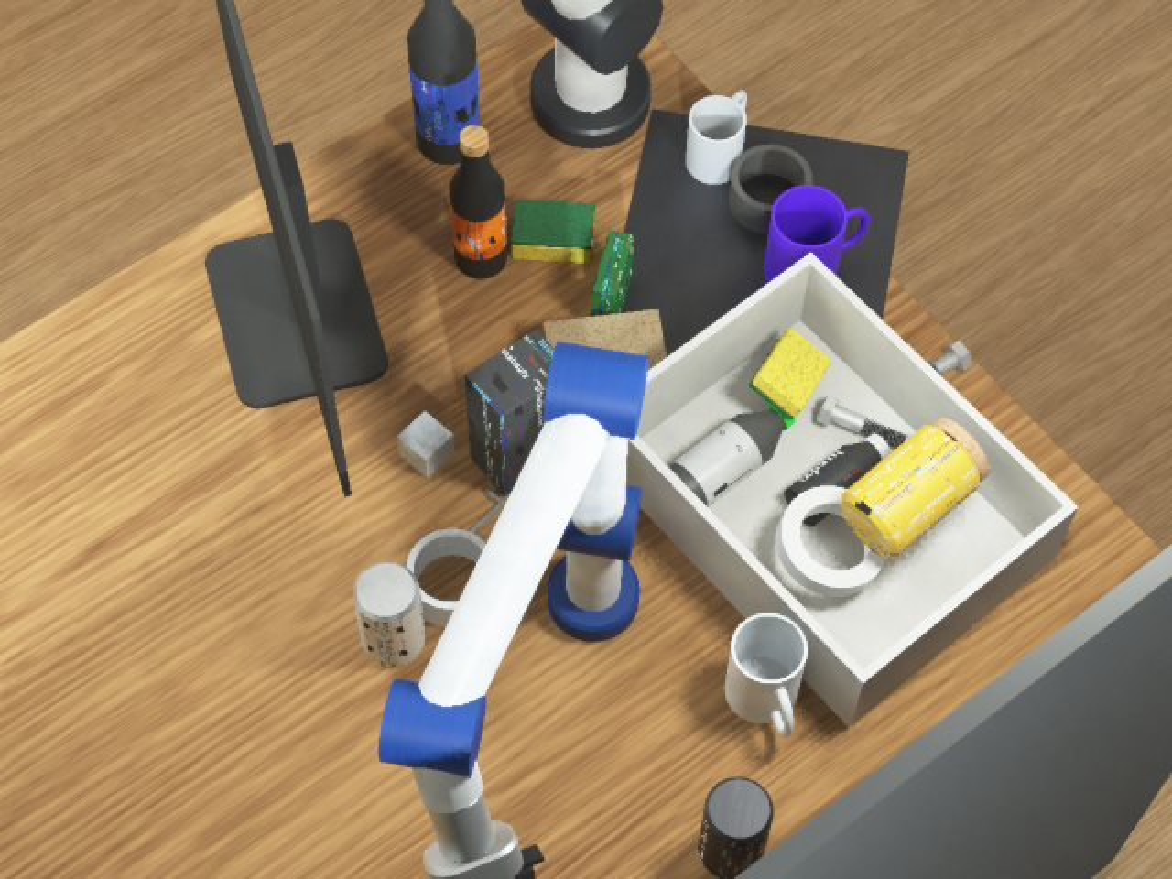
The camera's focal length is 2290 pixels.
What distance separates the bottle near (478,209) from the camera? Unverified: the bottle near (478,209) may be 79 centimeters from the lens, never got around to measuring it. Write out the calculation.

Real size ≈ 5.7 cm
Endpoints: (451, 202), (505, 200)
Size in pixels = √((505 - 451)² + (202 - 200)²) = 54 px
Depth = focal length · real size / size in pixels = 2290 · 5.7 / 54 = 241.7 cm
